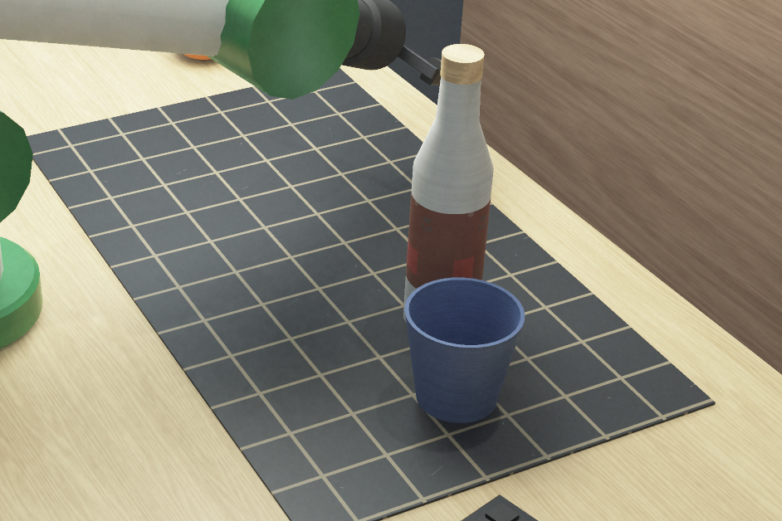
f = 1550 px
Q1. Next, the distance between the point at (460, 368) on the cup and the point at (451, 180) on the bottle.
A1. About 14.3 centimetres

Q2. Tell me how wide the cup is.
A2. About 7.6 centimetres

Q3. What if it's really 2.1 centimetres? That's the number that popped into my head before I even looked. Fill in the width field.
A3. About 7.6 centimetres

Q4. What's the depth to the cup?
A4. About 108.9 centimetres

